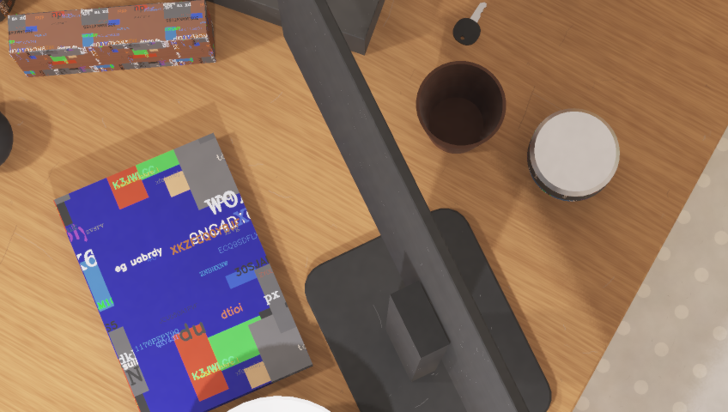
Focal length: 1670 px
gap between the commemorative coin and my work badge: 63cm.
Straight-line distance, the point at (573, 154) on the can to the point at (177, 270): 39cm.
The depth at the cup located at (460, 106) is 161cm.
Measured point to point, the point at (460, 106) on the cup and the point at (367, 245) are 16cm apart.
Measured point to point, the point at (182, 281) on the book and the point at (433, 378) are 25cm apart.
